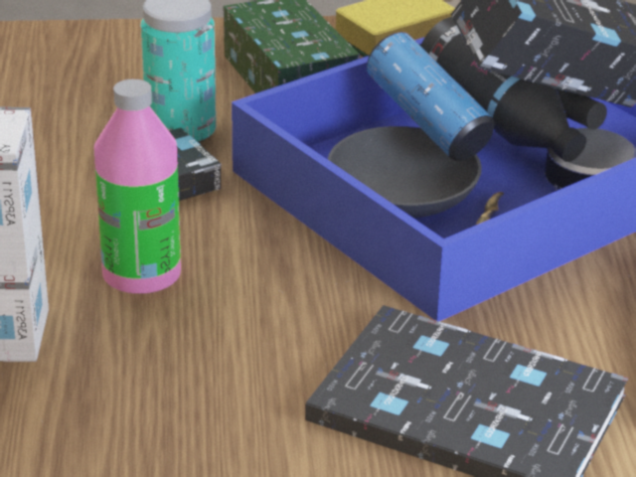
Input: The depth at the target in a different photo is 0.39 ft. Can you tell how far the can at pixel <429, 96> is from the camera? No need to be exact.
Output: It's about 5 ft away.
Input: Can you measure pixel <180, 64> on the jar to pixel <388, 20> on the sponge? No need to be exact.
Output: I get 1 ft.
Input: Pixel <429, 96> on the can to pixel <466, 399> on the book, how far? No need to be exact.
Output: 1 ft or so.
